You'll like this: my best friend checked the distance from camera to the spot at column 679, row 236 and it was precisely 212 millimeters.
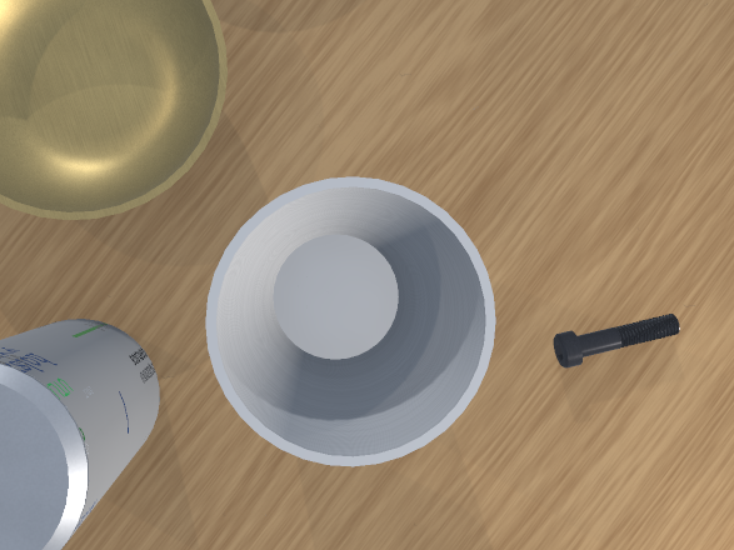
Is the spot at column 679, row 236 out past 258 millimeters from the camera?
No.
